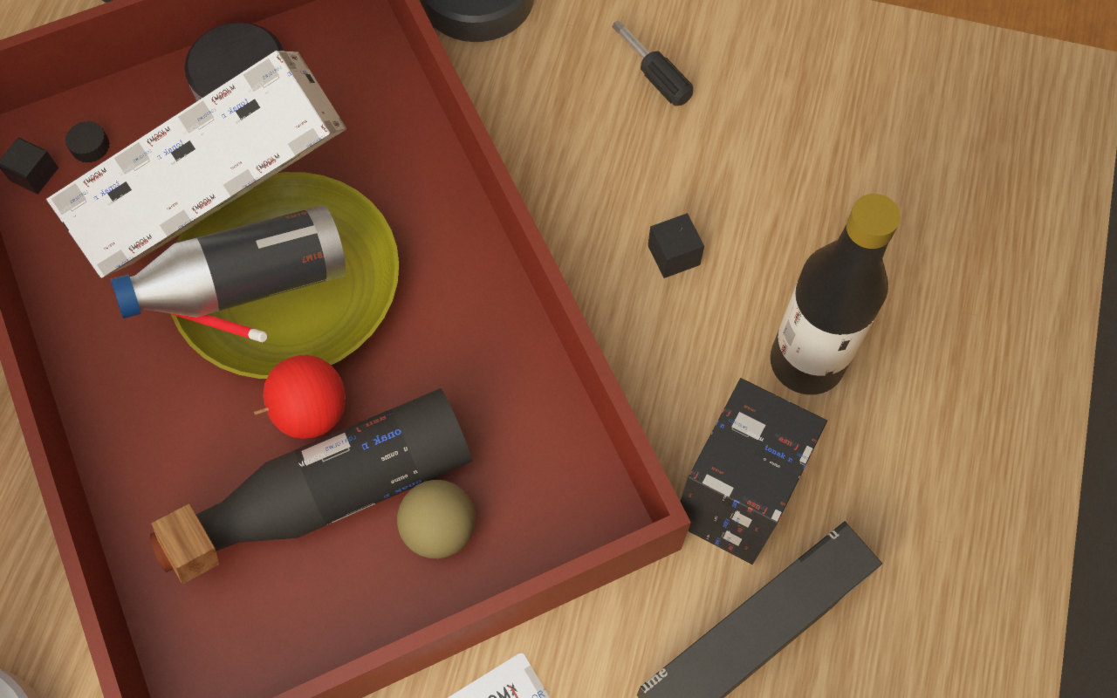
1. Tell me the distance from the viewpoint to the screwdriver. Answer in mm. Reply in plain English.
Roughly 1060 mm.
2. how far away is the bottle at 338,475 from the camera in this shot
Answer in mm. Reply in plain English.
875 mm from the camera.
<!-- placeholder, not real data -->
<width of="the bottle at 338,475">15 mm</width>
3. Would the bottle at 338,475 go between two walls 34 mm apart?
No
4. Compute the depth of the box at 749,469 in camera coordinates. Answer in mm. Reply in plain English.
Maybe 819 mm.
